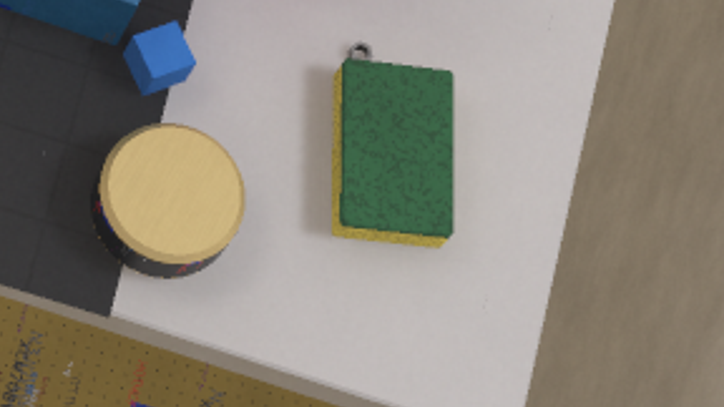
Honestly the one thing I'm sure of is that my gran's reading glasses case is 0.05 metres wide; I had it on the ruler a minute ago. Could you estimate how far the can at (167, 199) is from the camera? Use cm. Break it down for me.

Real size ≈ 8.2 cm
Opposite edges: (105, 159), (227, 240)
Size in the image = √((227 − 105)² + (240 − 159)²) = 146 px
Focal length ≈ 3190 px
Depth = focal length × real size ÷ size in the image = 3190 × 8.2 ÷ 146 = 179.2 cm
